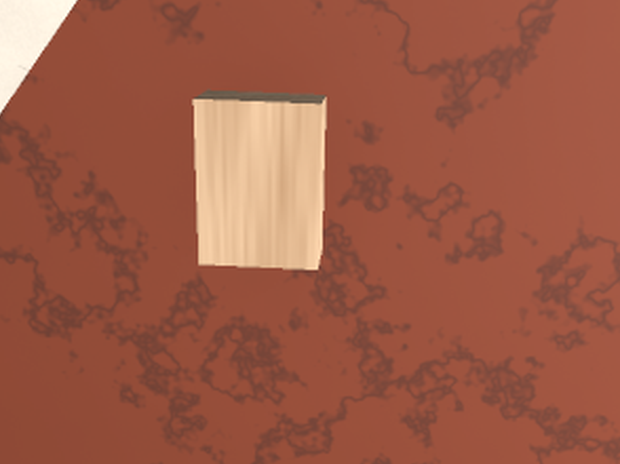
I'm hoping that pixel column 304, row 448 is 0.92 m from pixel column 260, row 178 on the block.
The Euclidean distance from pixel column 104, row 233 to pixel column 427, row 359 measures 0.091 m.
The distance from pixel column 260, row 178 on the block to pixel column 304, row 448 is 0.083 m.
